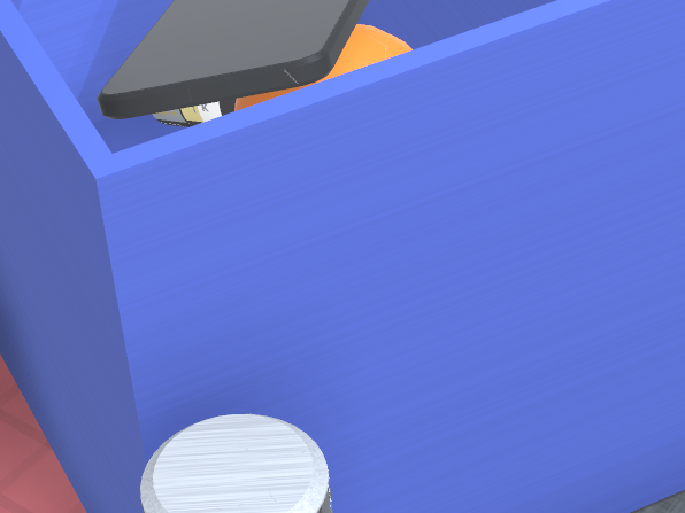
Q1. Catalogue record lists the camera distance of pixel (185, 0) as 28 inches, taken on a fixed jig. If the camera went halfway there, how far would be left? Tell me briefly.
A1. Going by the figure you gave, it's 14 inches.

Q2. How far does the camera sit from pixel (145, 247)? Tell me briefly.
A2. Depth: 22.2 inches.

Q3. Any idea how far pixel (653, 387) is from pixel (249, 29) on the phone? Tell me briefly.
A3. I get 5.9 inches.

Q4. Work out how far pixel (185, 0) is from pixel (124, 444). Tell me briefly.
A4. It comes to 5.9 inches.

